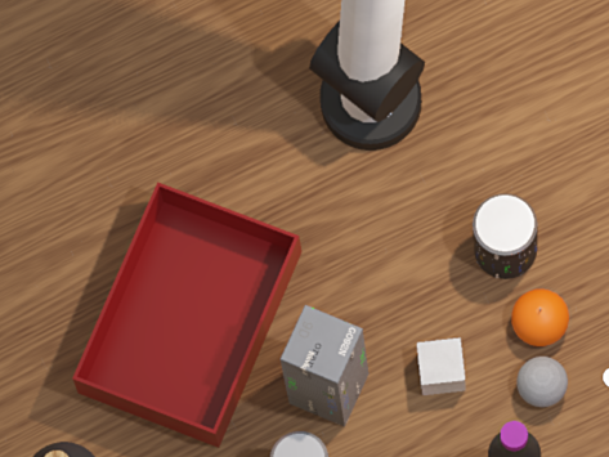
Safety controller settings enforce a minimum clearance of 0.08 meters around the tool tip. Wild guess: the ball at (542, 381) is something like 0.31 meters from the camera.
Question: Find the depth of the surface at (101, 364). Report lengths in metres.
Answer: 5.57 meters

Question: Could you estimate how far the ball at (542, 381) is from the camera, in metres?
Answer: 5.48 meters

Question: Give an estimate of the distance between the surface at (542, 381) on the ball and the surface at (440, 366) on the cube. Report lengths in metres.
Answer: 0.12 meters

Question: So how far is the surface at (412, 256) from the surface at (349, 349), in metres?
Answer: 0.27 meters

